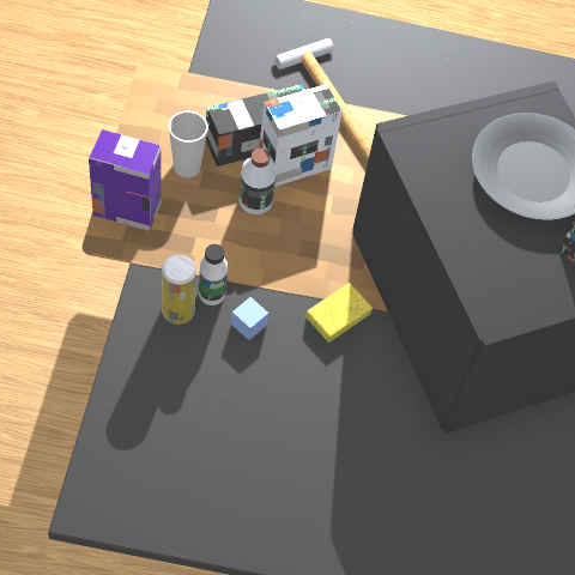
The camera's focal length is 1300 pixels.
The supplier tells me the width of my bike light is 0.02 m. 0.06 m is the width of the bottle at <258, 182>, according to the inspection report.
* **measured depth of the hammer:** 2.66 m
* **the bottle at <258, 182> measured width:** 0.06 m
